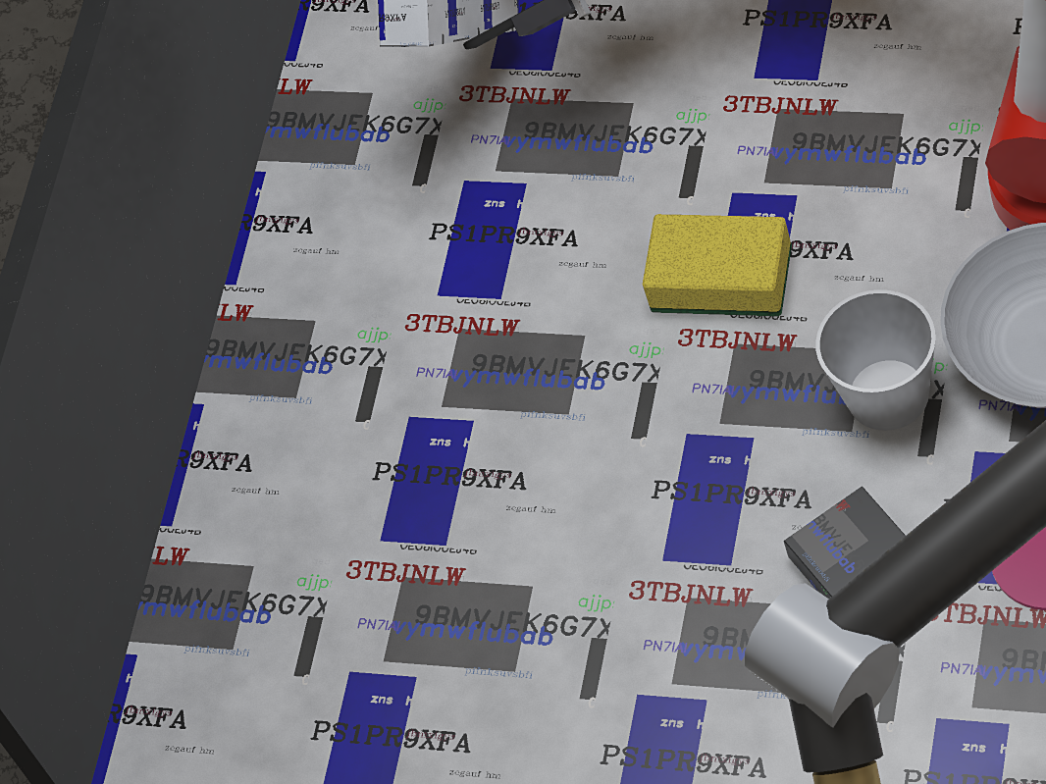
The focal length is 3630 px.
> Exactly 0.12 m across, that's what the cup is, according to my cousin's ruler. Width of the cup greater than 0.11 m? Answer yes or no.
yes
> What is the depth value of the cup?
around 3.67 m
